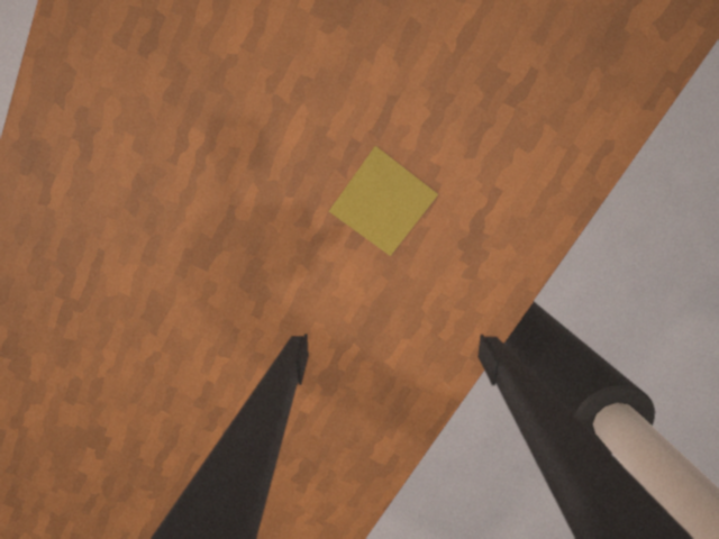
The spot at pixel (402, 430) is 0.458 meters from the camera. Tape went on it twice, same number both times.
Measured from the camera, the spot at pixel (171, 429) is 0.458 meters away.
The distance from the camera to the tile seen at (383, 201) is 0.382 meters.
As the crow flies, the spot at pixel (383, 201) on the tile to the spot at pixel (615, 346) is 1.269 meters.
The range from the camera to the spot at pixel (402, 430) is 0.458 meters.
